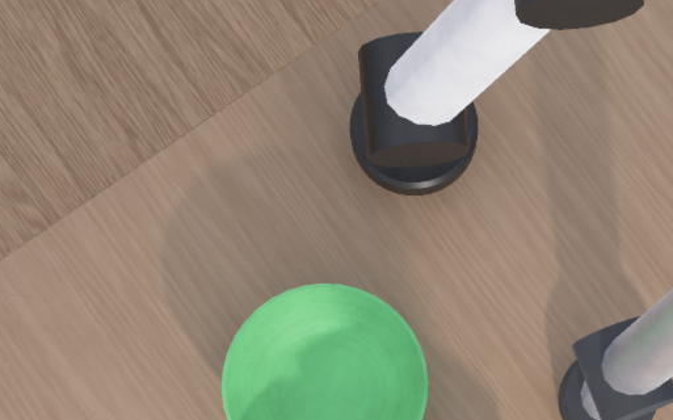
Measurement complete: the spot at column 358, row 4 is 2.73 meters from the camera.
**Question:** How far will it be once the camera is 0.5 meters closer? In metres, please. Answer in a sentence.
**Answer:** It works out to 2.23 meters.

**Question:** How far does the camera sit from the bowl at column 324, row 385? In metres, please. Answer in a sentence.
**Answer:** It's 1.72 meters away.

